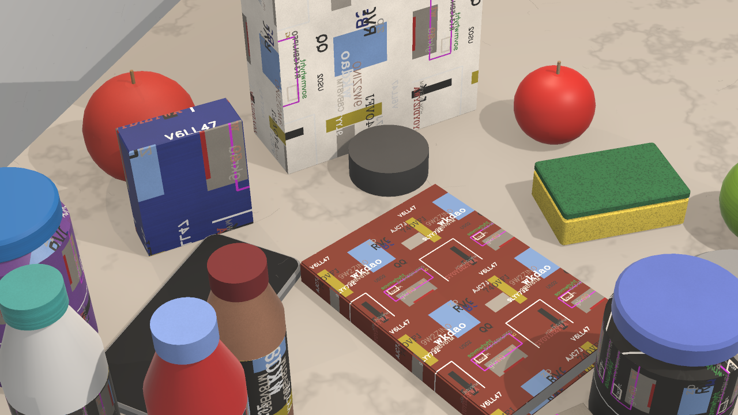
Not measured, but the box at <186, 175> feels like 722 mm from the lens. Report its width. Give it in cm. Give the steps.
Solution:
Depth ≈ 71.7 cm
Edges: (128, 193), (246, 160)
Span in the image = √((246 − 128)² + (193 − 160)²) = 123 px
Focal length ≈ 1100 px
Actual span = depth × span in the image / focal length = 71.7 × 123 / 1100 = 8.0 cm
